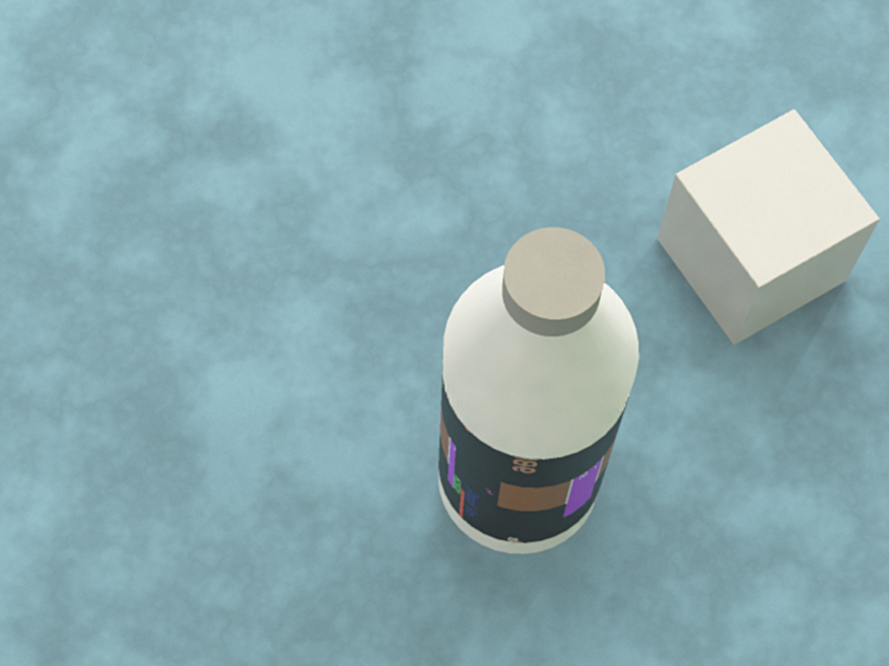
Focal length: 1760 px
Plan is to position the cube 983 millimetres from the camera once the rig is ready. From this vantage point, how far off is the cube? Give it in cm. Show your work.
True size ≈ 7.7 cm
Endpoints: (687, 280), (841, 169)
Size in the image = √((841 - 687)² + (280 - 169)²) = 190 px
Depth = focal length · true size / size in the image = 1760 · 7.7 / 190 = 71.3 cm
